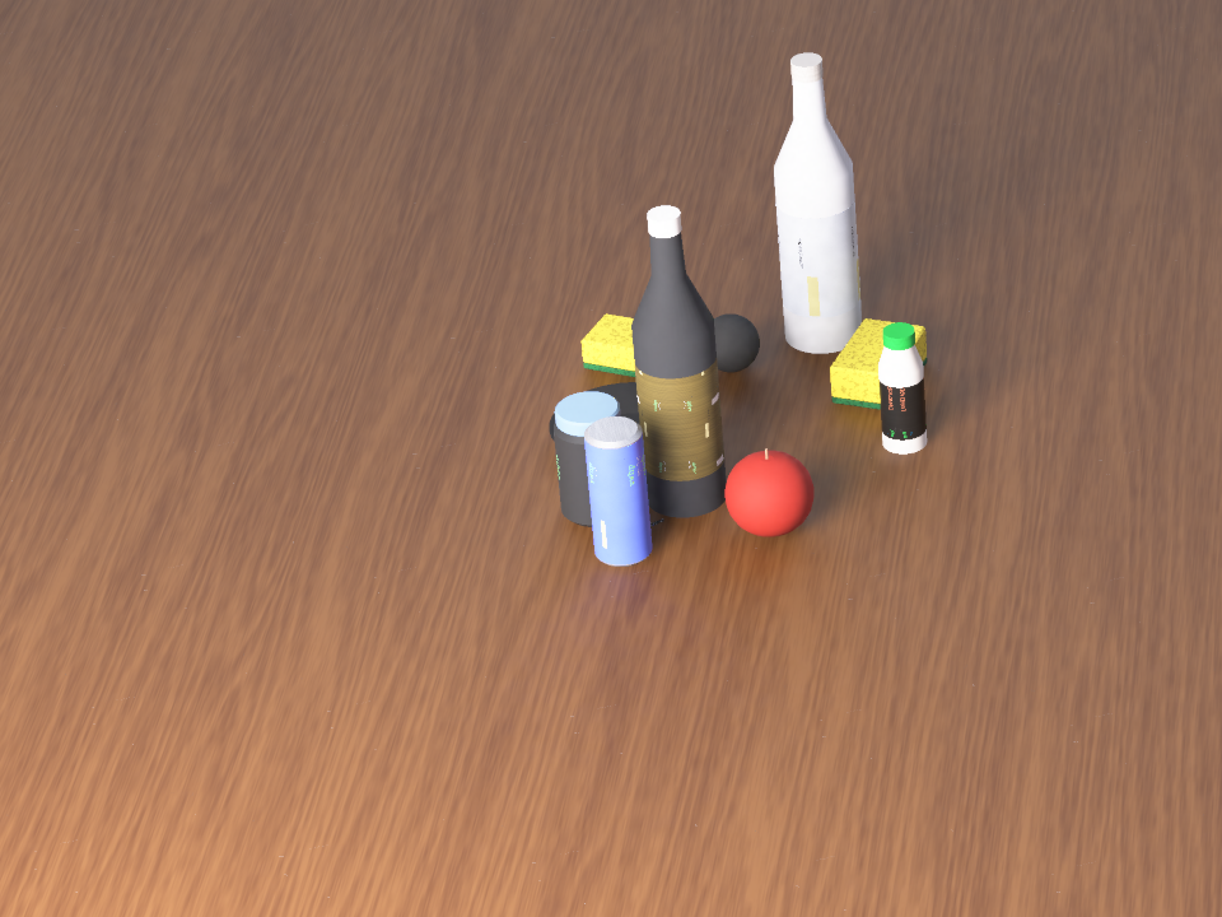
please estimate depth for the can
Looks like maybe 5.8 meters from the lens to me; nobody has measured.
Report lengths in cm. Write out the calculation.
True span ≈ 14.1 cm
Edges: (611, 416), (625, 566)
Span in the image = √((625 - 611)² + (566 - 416)²) = 151 px
Focal length ≈ 5180 px
Distance = focal length × true span / span in the image = 5180 × 14.1 / 151 = 483.7 cm
